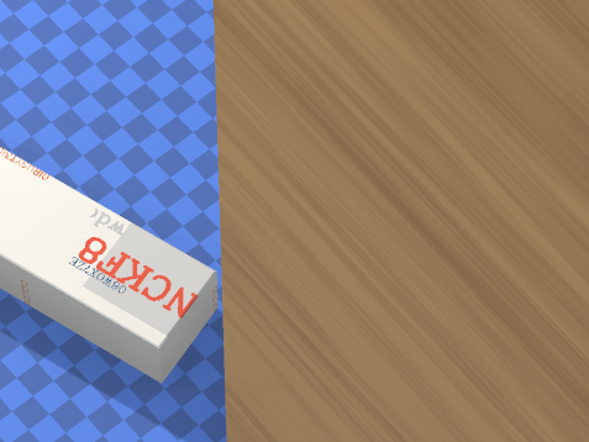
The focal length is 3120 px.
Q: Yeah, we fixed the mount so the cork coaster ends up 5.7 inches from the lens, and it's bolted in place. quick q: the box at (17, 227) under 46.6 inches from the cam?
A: Nope.
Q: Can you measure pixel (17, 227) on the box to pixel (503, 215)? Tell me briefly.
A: It's about 19.9 inches.
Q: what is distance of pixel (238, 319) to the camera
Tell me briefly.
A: Depth: 49.5 inches.
